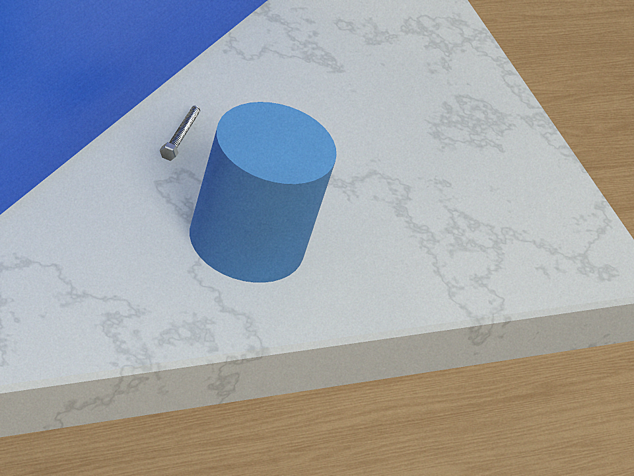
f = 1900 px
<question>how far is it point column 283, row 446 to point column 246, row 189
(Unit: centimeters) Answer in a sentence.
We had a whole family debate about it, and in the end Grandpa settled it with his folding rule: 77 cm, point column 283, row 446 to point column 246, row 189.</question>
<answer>In the real scene, point column 283, row 446 and point column 246, row 189 are separated by 77 cm, point to point.</answer>
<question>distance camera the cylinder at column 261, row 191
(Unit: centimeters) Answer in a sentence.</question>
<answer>Seen from the camera, the cylinder at column 261, row 191 lies at a depth of 60 cm.</answer>
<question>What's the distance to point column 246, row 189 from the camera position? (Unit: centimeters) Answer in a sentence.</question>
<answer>The camera is separated from point column 246, row 189 by 60.1 cm.</answer>
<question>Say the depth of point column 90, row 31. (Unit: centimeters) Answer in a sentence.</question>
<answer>Along the camera's viewing axis, point column 90, row 31 is 60.5 cm out.</answer>
